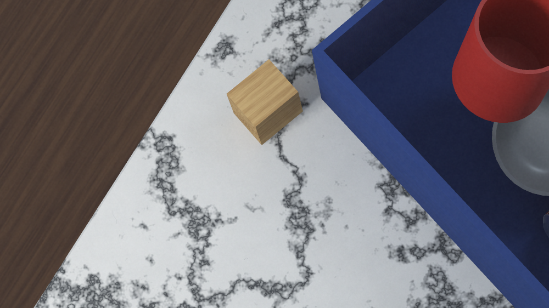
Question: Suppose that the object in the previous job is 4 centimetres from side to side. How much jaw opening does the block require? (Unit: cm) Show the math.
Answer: Depth ≈ 131.9 cm
Endpoints: (241, 121), (289, 82)
Span in pixels = √((289 - 241)² + (121 - 82)²) = 62 px
Focal length ≈ 1740 px
Actual span = depth · span in pixels / focal length = 131.9 · 62 / 1740 = 4.7 cm
